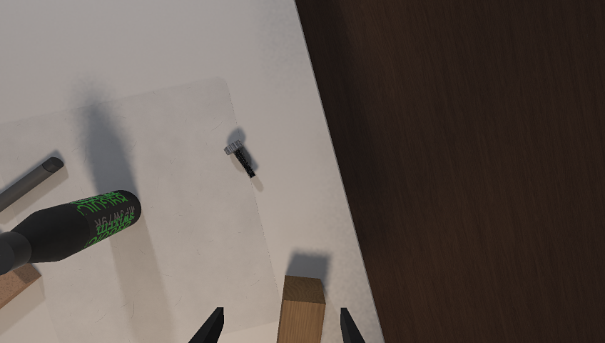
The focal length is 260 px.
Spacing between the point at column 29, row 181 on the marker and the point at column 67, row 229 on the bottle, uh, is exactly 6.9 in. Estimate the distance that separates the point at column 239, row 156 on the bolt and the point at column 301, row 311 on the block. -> roughly 8.9 in
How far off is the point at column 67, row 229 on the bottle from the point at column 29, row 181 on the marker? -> 6.9 in
